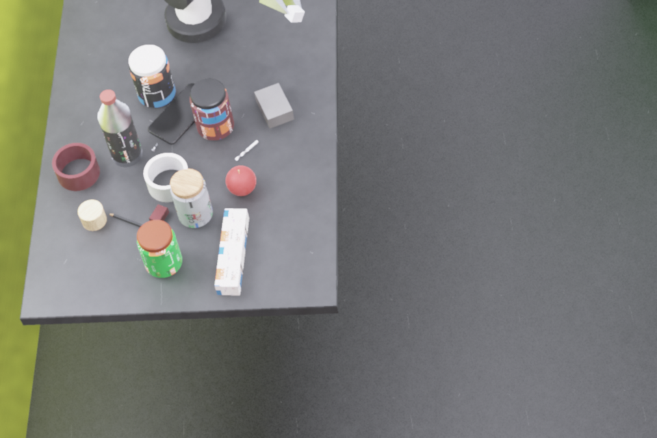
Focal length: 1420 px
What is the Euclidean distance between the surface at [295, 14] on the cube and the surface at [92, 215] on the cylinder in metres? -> roughly 0.58 m
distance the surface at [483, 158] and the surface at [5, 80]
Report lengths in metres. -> roughly 1.28 m
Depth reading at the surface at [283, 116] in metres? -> roughly 3.02 m
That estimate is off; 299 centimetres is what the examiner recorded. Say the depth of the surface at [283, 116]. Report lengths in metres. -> 2.99 m
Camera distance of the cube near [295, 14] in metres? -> roughly 2.86 m
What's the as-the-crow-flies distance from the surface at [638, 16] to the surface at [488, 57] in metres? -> roughly 0.45 m
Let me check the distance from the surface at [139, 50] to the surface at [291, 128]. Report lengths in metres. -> roughly 0.36 m
